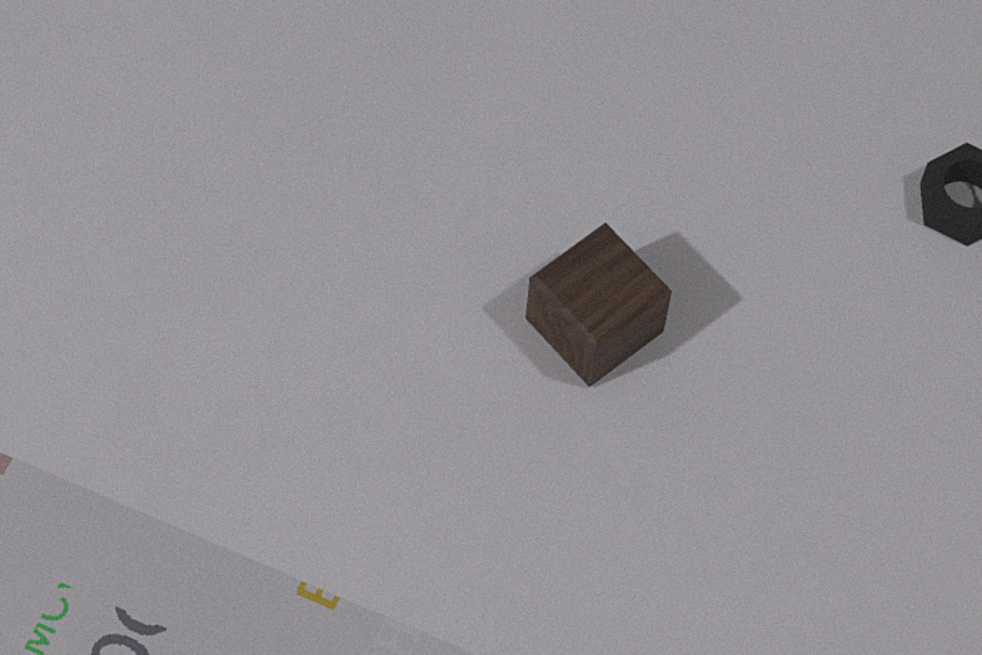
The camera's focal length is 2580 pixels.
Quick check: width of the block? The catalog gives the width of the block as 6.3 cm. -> 6.3 cm
